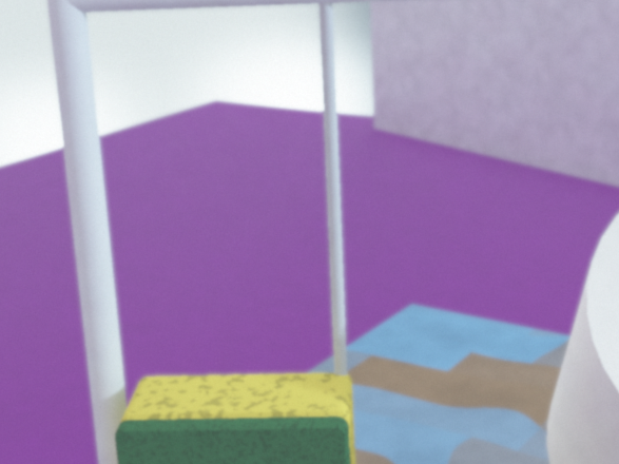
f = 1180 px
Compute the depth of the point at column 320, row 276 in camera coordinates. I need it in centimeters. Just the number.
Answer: 374.1
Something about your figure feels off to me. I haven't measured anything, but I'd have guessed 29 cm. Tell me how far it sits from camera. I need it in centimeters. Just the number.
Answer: 374.1
